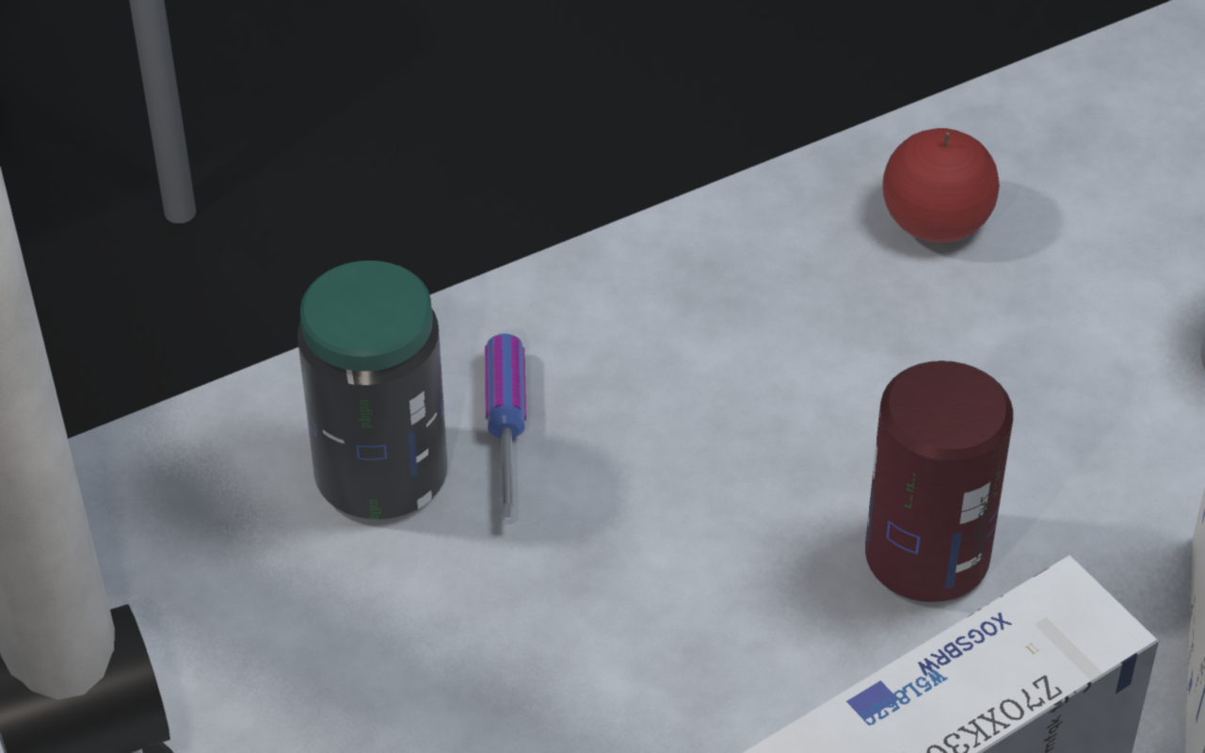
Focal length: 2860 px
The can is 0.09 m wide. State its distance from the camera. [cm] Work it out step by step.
True size ≈ 9.0 cm (as stated)
Edge pixels: (873, 474), (1002, 488)
Apparent size = √((1002 − 873)² + (488 − 474)²) = 130 px
Depth = focal length × true size ÷ apparent size = 2860 × 9.0 ÷ 130 = 198.0 cm
